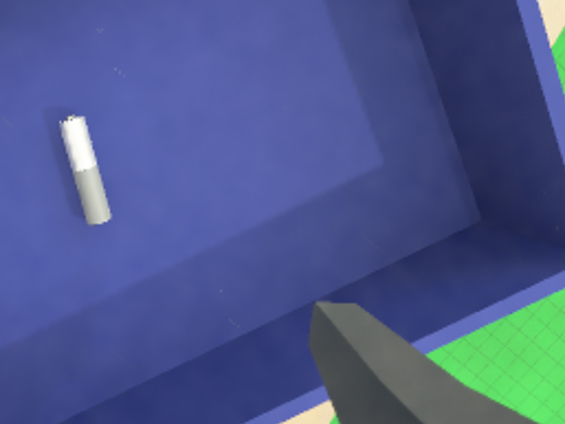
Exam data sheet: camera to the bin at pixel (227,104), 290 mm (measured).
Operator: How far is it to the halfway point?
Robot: 145 mm
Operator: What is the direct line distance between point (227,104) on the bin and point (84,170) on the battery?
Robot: 69 mm
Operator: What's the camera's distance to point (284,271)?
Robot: 315 mm
